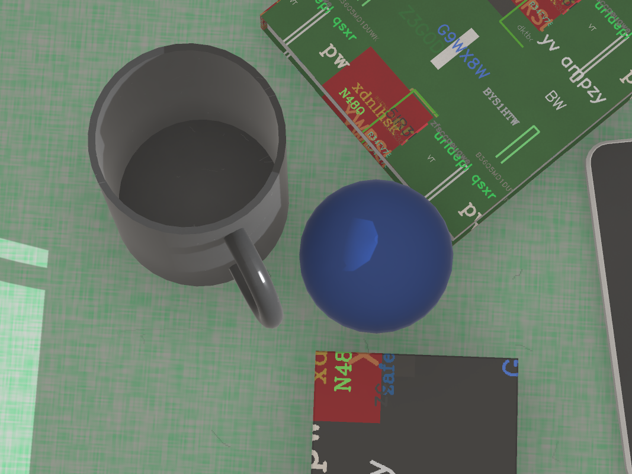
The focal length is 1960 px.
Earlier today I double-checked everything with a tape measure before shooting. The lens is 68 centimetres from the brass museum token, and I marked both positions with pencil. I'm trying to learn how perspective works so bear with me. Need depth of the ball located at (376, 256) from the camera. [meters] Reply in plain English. 0.817 metres or so.
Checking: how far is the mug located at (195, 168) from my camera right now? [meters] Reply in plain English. The depth is 0.889 metres.
